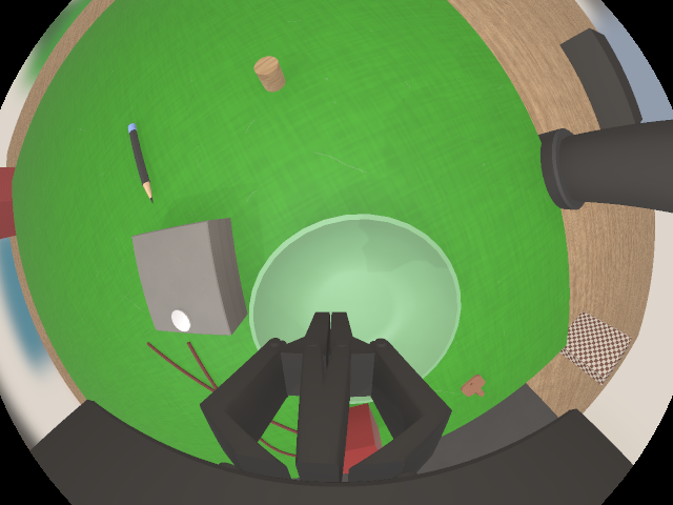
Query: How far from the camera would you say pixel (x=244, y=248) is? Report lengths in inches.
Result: The distance between the lens and pixel (x=244, y=248) is 6.5 inches.
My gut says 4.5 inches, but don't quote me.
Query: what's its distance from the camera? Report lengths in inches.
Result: The distance from the camera to pixel (x=244, y=248) is 6.5 inches.
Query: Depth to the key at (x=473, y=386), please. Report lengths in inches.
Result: The distance between the lens and the key at (x=473, y=386) is 7.7 inches.
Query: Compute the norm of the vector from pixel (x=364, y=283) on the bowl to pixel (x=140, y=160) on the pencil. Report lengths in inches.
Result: Measured point to point, pixel (x=364, y=283) on the bowl and pixel (x=140, y=160) on the pencil are 9 inches apart.
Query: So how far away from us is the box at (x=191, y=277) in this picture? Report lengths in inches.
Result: The distance from the camera to the box at (x=191, y=277) is 5.1 inches.
